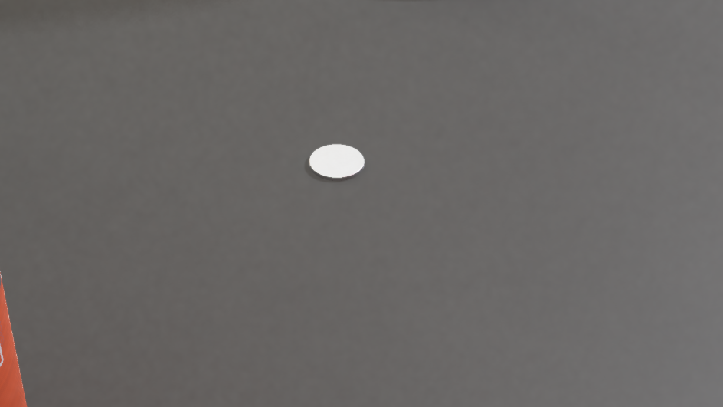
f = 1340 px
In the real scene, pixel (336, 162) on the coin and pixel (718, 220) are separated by 14.2 cm, point to point.
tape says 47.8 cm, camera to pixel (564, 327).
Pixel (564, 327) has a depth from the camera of 47.8 cm.
